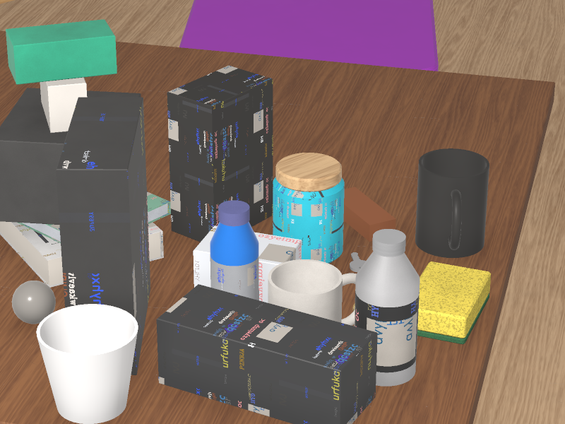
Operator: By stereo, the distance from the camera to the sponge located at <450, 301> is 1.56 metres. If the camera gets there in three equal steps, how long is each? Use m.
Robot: 0.52
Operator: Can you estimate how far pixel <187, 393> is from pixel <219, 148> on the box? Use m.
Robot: 0.32
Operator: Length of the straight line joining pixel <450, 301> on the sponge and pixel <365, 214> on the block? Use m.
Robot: 0.22
